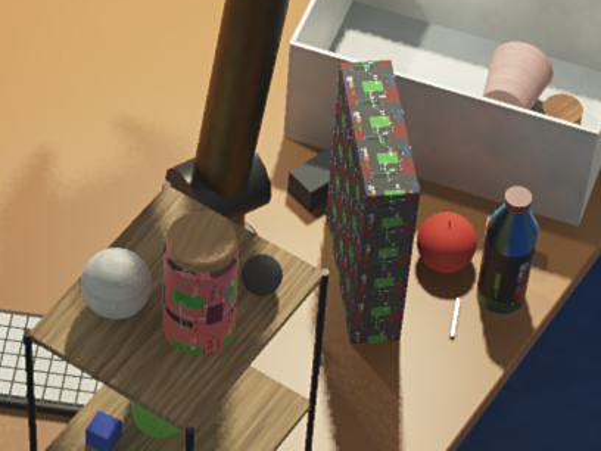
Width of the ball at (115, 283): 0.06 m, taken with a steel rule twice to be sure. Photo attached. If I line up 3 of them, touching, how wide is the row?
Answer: 0.18 m
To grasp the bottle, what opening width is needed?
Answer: approx. 0.05 m
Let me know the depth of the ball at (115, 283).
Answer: approx. 2.11 m
